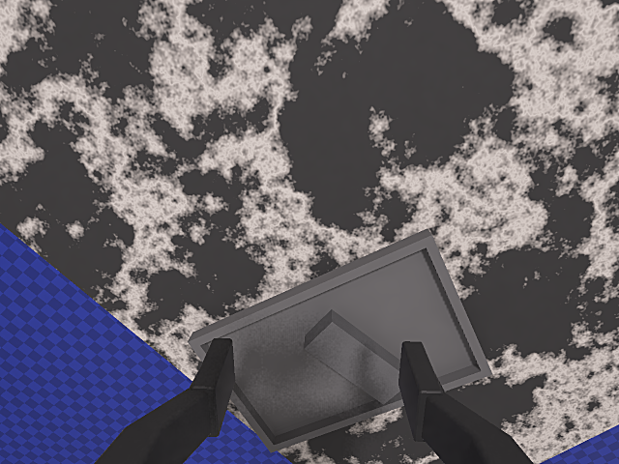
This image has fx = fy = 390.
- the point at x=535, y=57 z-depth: 0.199 metres
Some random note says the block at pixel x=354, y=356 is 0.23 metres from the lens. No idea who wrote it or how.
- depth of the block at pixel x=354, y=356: 0.25 metres
